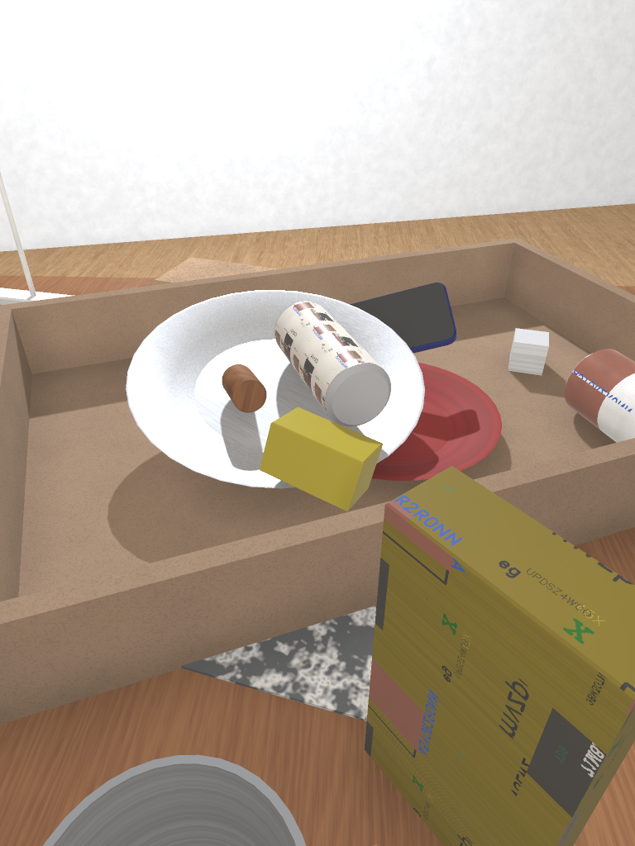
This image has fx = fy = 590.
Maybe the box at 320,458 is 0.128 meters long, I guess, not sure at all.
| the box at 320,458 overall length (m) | 0.076 |
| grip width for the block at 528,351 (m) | 0.035 |
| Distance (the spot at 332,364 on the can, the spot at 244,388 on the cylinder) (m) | 0.075 |
